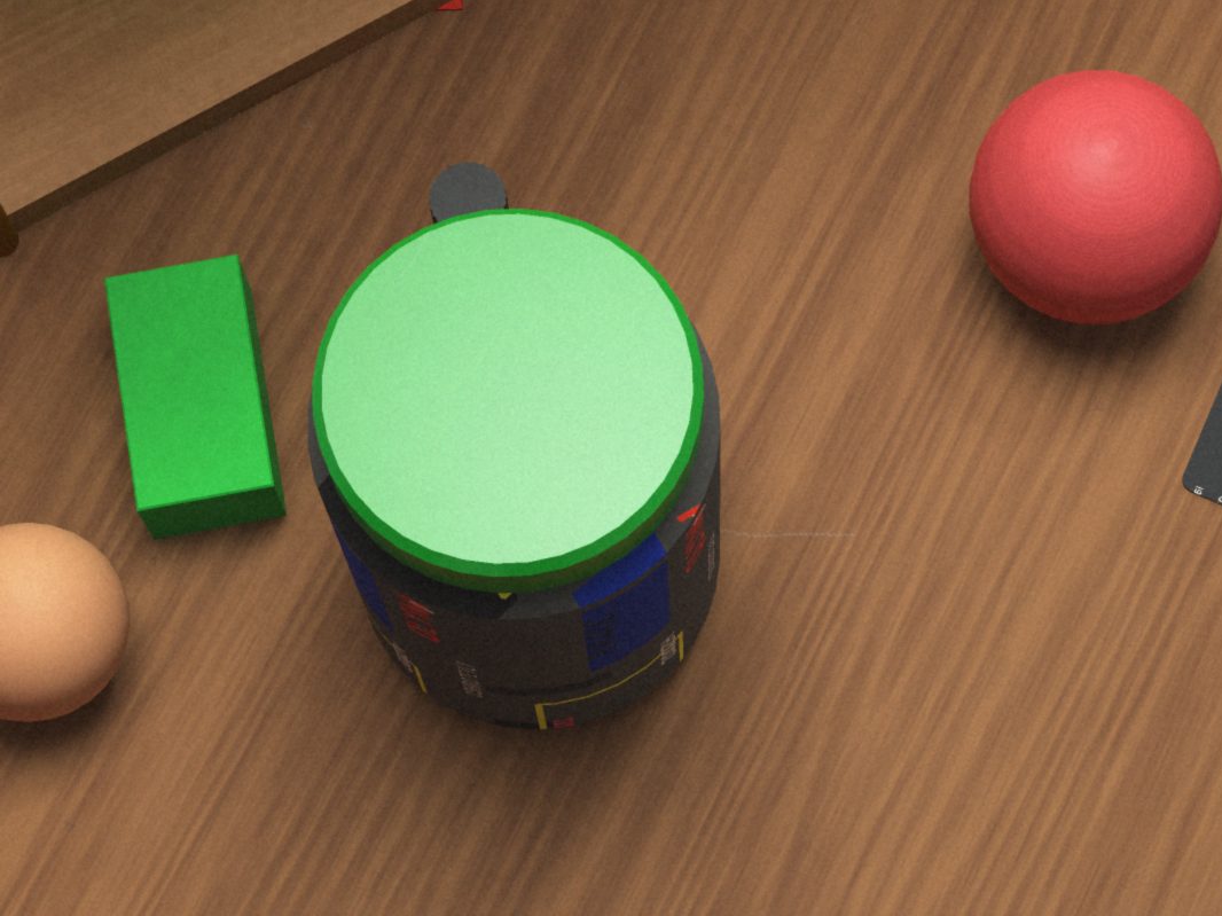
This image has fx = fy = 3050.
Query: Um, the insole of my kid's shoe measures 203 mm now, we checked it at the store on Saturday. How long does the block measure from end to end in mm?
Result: approx. 59 mm
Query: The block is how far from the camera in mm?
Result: approx. 674 mm
